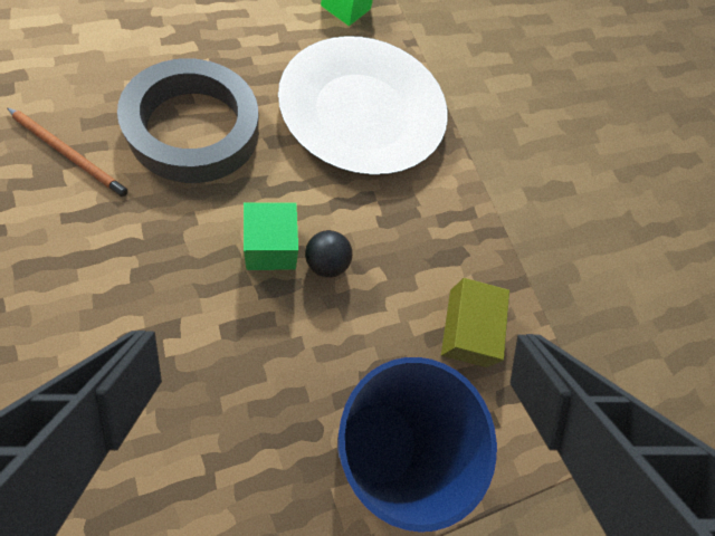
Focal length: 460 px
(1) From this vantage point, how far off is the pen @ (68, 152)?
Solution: about 356 mm
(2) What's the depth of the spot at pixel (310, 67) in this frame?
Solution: about 423 mm
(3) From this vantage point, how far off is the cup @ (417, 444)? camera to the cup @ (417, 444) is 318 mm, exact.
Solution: 318 mm
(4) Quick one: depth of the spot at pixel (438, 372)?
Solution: about 251 mm
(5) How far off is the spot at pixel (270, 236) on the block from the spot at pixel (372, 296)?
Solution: about 94 mm
